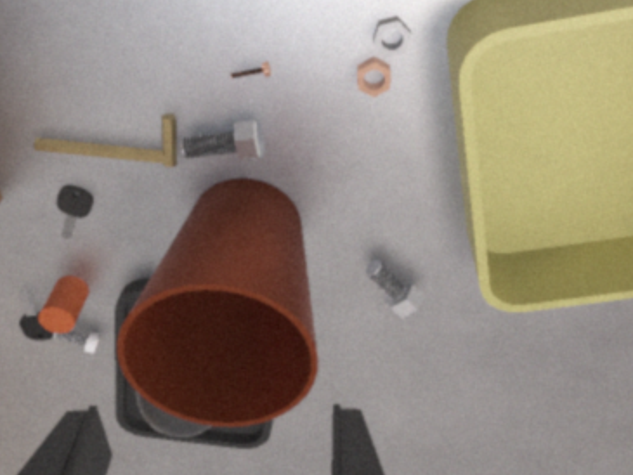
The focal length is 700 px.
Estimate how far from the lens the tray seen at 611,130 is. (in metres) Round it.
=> 0.35
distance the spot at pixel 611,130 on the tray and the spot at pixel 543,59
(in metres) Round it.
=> 0.06
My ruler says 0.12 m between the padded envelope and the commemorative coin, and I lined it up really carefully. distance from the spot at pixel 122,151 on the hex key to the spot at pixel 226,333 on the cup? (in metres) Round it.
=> 0.11
